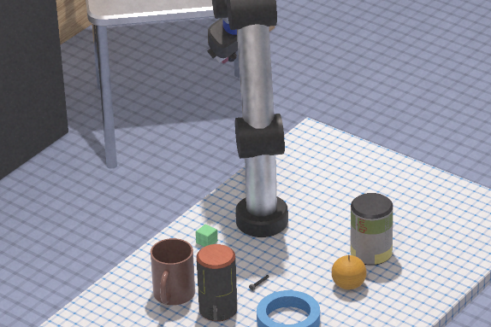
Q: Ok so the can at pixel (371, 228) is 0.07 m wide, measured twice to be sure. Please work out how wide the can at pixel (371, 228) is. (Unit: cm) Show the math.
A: Actual span: about 7.0 cm, as given
So the width is 7.0 cm.
